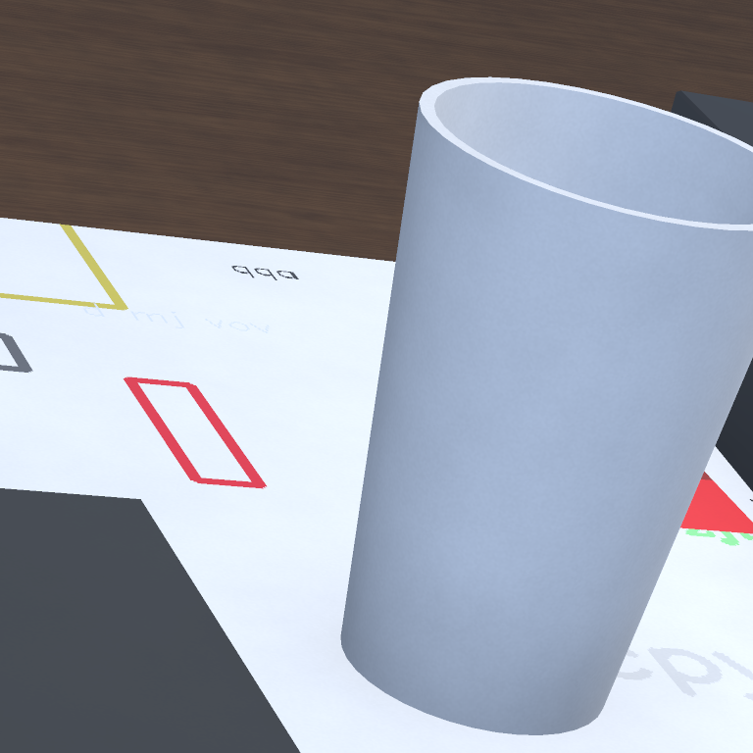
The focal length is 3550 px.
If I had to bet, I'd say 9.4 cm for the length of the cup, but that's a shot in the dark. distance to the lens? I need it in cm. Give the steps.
Actual size ≈ 13.1 cm
Edges: (388, 693), (639, 102)
Apparent size = √((639 − 388)² + (693 − 102)²) = 642 px
Depth = focal length × actual size / apparent size = 3550 × 13.1 / 642 = 72.4 cm
